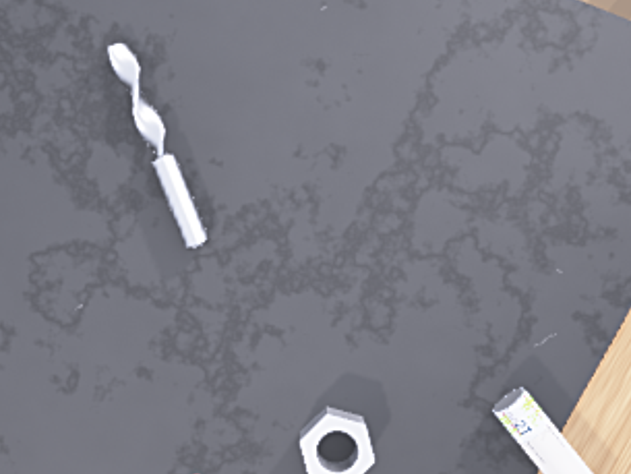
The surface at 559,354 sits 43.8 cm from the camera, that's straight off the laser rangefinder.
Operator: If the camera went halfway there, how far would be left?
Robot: It works out to 21.9 cm.
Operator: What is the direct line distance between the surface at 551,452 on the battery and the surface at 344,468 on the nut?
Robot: Measured point to point, the surface at 551,452 on the battery and the surface at 344,468 on the nut are 10.9 cm apart.
